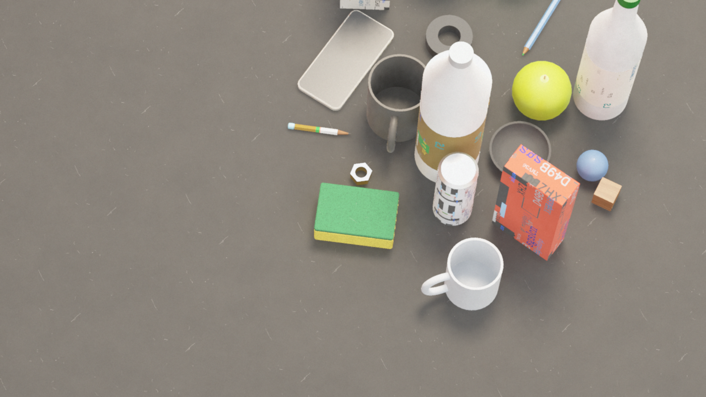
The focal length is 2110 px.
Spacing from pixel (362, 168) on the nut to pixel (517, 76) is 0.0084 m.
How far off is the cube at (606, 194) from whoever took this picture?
The depth is 2.85 m.
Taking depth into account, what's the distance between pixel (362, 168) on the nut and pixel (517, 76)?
About 0.25 m, going by the photo. Is 0.0084 m a typo?
